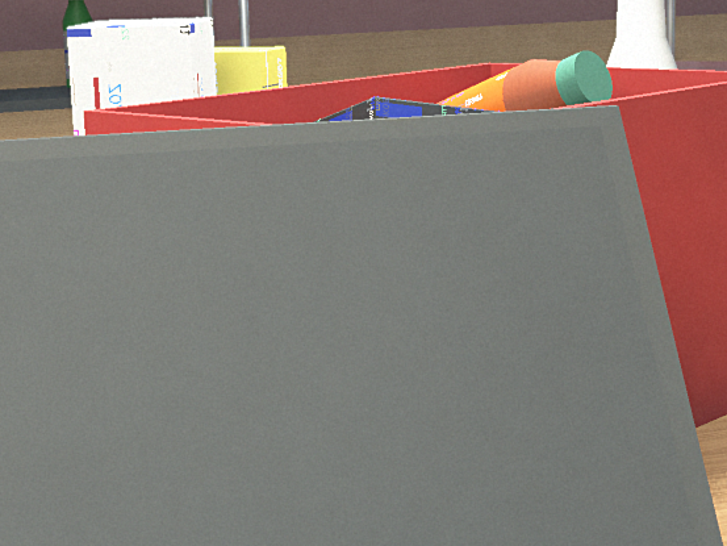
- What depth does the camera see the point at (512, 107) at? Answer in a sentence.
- It's 83cm away.
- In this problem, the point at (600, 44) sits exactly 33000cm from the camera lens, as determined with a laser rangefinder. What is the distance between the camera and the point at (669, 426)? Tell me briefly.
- Looks like 53cm.
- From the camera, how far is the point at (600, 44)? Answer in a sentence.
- 33000cm can't be right. It looks like about 364cm.
